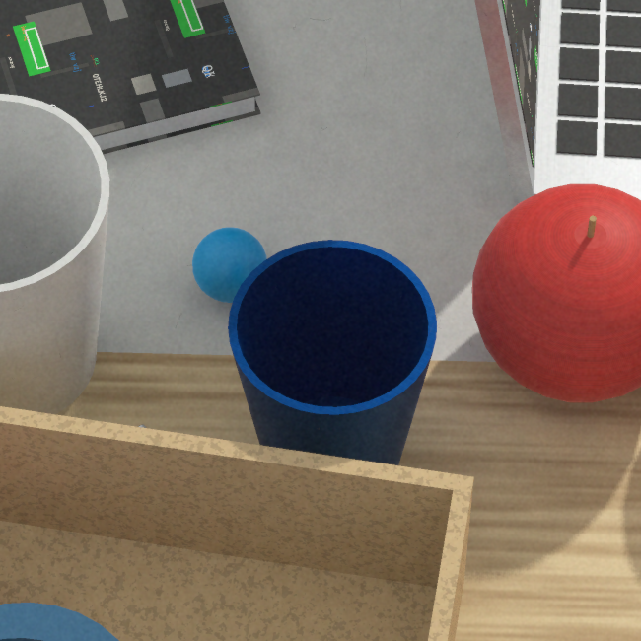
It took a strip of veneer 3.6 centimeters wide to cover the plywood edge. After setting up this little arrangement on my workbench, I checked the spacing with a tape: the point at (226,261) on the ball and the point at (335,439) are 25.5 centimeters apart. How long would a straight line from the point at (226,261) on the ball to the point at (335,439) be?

25.5 centimeters

